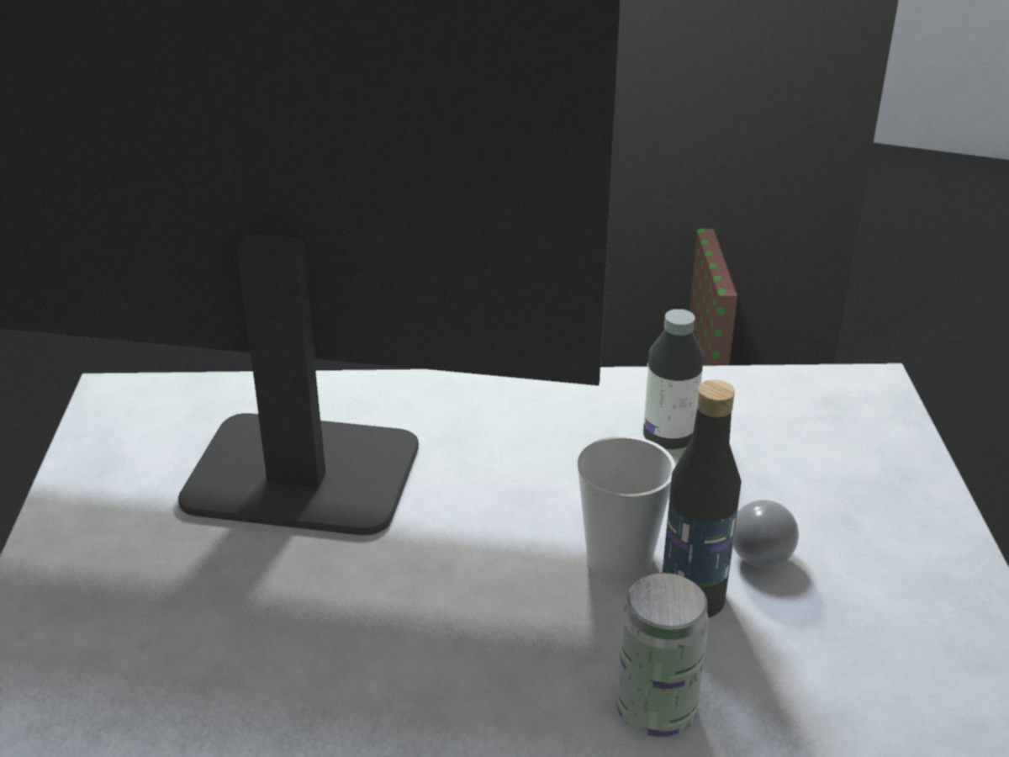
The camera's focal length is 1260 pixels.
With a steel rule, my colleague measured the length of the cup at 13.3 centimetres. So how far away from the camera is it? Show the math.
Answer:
True span ≈ 13.3 cm (given)
Endpoints: (604, 577), (631, 437)
Span in the image = √((631 - 604)² + (577 - 437)²) = 143 px
Depth = focal length × true span / span in the image = 1260 × 13.3 / 143 = 117.2 cm
